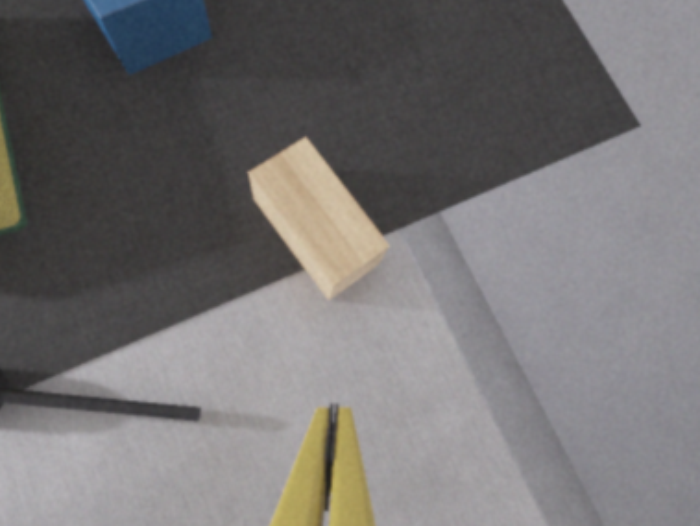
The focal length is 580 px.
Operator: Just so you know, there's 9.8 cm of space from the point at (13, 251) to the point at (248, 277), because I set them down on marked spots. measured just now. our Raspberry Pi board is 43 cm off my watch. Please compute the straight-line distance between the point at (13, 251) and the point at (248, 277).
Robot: 9.8 cm
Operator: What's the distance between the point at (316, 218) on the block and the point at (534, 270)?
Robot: 71.3 cm
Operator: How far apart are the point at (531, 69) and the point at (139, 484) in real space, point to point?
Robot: 26.6 cm
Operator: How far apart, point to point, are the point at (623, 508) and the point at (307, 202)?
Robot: 94 cm
